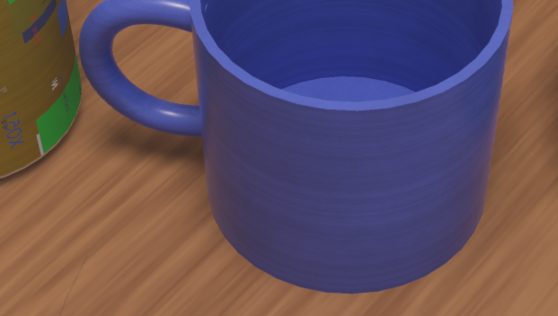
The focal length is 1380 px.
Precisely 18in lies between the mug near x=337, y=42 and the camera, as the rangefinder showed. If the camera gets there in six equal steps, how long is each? 3in.
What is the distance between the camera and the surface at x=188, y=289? About 16.5in.
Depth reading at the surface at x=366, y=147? About 14.4in.
